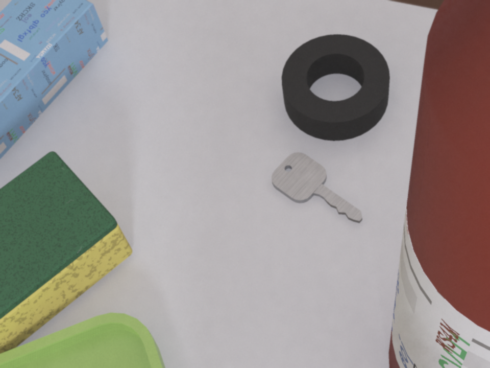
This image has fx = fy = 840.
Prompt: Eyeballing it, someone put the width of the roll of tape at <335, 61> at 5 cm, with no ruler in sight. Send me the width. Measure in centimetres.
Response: 6 cm

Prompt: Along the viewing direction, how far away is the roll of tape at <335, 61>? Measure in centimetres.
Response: 48 cm

